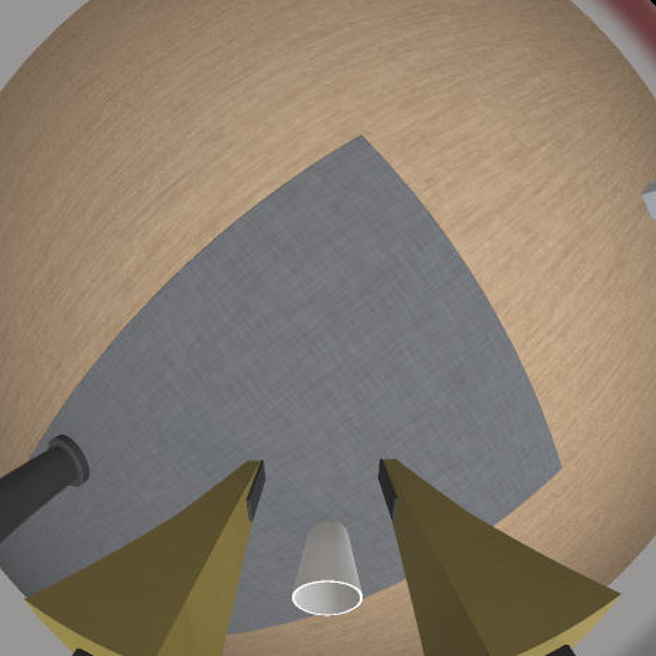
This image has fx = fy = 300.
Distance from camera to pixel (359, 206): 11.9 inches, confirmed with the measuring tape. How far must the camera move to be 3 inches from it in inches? That comes to 8.9 inches.
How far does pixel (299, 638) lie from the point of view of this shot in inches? The depth of pixel (299, 638) is 54.4 inches.
